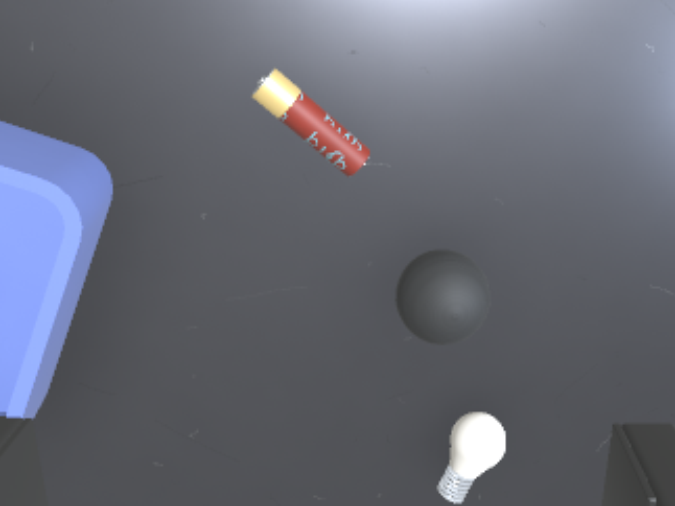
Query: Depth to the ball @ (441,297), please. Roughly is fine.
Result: 28 cm.
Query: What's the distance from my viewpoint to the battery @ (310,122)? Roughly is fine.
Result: 27 cm.
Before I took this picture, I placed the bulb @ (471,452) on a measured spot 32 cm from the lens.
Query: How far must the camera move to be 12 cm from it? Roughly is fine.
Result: 20 cm.
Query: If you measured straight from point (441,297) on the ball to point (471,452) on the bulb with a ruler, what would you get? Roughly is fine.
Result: 9 cm.
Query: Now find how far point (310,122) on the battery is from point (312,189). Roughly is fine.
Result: 3 cm.
